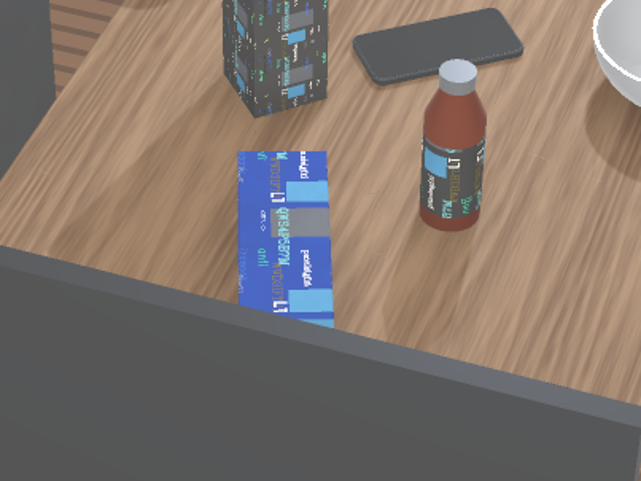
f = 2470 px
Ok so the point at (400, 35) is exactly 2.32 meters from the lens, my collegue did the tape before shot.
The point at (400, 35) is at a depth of 2.32 meters.
